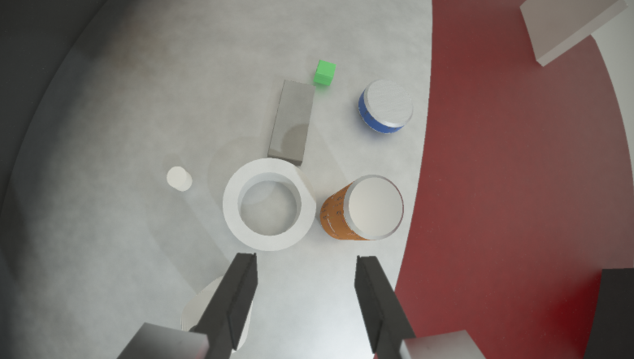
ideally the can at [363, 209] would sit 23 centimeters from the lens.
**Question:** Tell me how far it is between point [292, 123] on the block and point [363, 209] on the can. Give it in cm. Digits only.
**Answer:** 17.2

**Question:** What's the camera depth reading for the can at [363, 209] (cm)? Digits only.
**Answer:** 25.7

